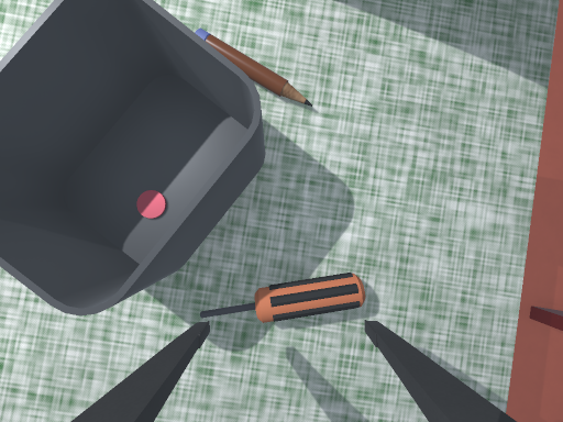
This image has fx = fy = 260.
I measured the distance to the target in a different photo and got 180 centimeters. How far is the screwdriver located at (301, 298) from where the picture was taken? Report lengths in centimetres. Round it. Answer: Relative to the camera, the screwdriver located at (301, 298) sits at a depth of 16 centimeters.
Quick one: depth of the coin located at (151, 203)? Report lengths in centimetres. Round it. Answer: Relative to the camera, the coin located at (151, 203) sits at a depth of 18 centimeters.
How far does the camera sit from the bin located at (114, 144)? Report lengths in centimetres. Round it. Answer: In camera coordinates, the bin located at (114, 144) has a depth of 18 centimeters.
